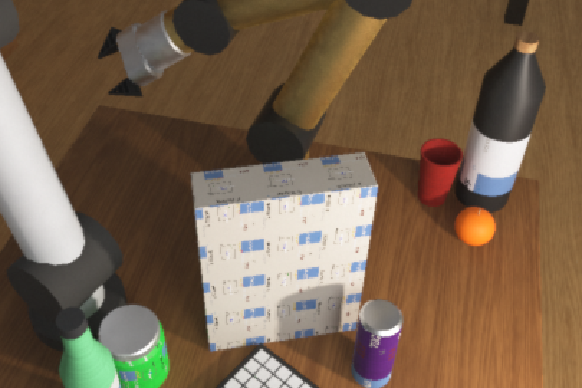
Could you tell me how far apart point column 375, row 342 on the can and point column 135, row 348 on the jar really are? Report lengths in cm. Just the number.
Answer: 29.2
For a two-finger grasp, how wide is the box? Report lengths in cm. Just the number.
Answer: 20.6
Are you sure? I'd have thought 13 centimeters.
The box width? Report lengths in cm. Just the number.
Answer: 20.6
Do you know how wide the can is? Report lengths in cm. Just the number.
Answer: 5
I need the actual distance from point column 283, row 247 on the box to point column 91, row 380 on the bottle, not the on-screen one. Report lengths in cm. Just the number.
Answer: 26.3
